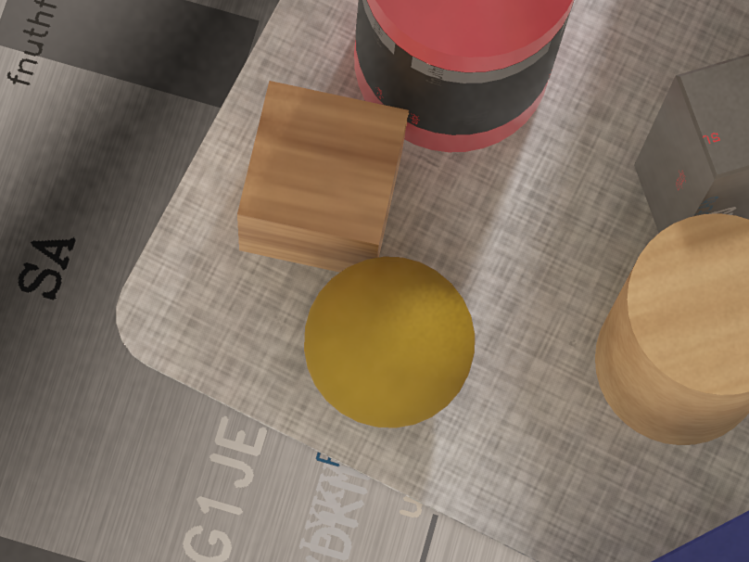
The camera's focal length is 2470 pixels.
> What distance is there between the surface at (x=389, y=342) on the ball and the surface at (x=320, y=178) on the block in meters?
0.048 m
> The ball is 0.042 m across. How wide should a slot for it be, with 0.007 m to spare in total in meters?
That comes to 0.049 m.
